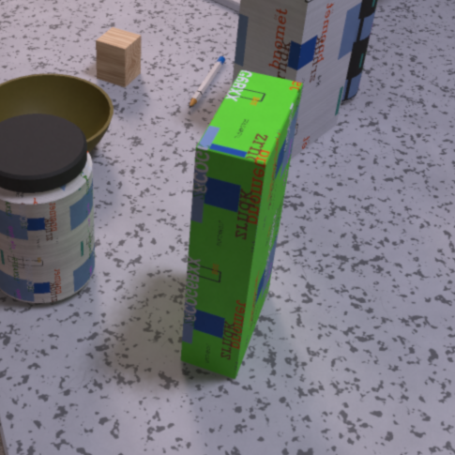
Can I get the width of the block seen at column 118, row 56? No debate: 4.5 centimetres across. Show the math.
Real span = 4.5 cm, as given
Answer: 4.5 cm
